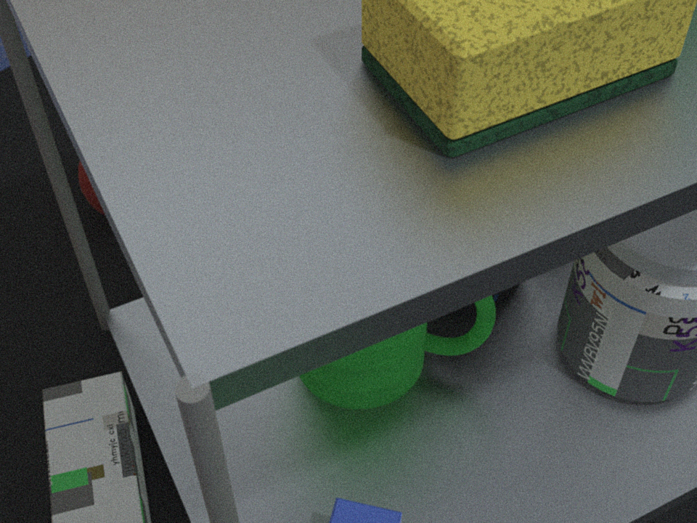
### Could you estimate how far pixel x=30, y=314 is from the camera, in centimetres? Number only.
59.3

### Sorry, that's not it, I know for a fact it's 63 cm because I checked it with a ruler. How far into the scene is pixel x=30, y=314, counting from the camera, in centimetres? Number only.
63

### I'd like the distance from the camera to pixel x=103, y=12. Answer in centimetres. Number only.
34.7

